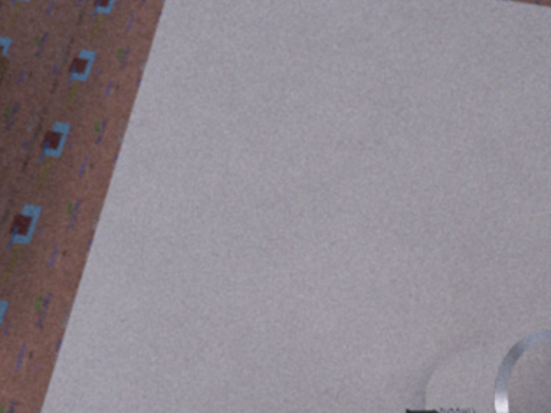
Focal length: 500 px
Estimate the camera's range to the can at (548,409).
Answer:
8.9 inches.
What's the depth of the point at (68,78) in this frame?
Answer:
58.6 inches.
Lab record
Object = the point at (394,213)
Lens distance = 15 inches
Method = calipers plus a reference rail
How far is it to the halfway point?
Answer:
7.5 inches.
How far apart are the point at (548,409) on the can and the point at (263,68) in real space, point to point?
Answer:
12.6 inches.
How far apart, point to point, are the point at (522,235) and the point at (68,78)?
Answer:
56.3 inches.
